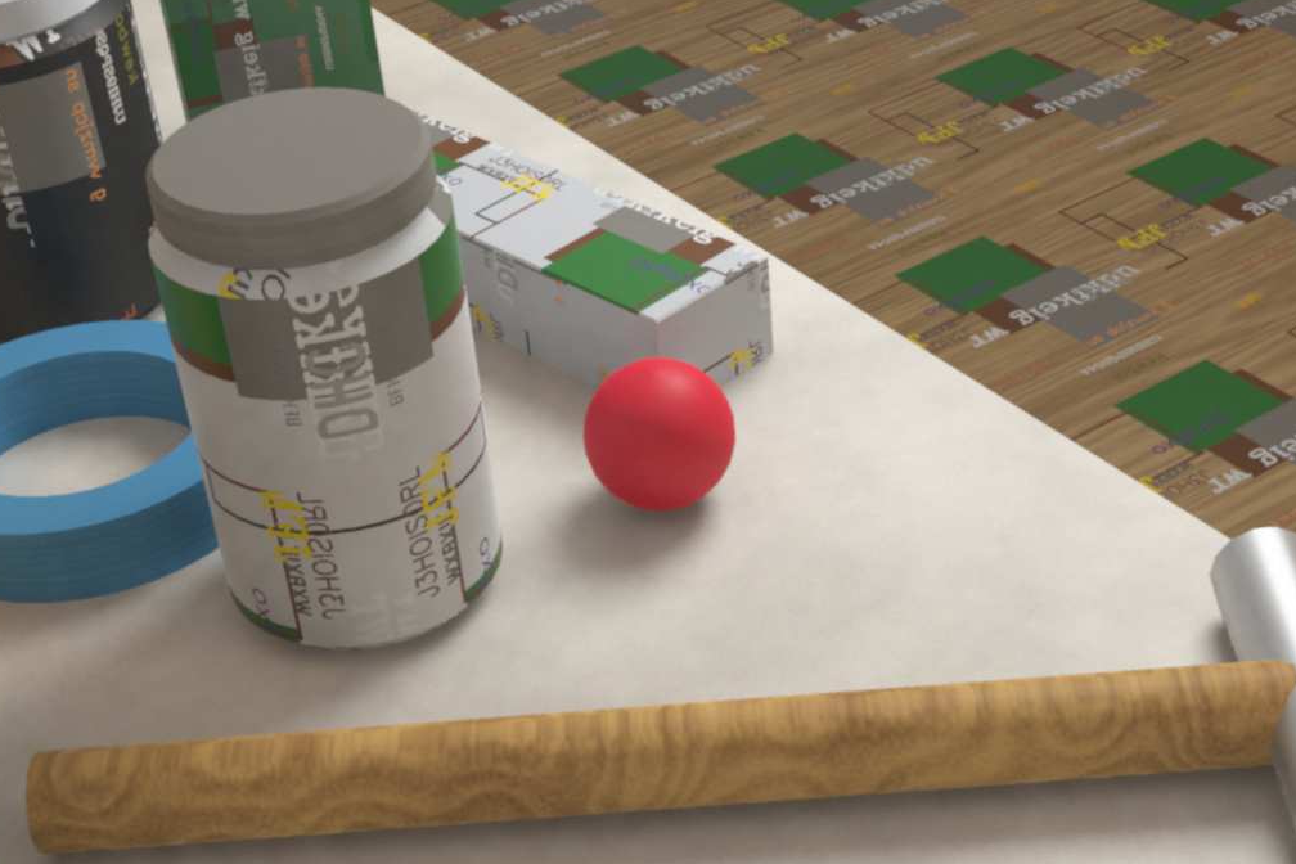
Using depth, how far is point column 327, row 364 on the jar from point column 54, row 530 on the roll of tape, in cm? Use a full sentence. The segment joining point column 327, row 364 on the jar and point column 54, row 530 on the roll of tape has a length of 11.9cm.
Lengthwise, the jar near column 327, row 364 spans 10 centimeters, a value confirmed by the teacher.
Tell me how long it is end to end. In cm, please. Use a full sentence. The true length of the jar near column 327, row 364, not its pixel size, is 10cm.
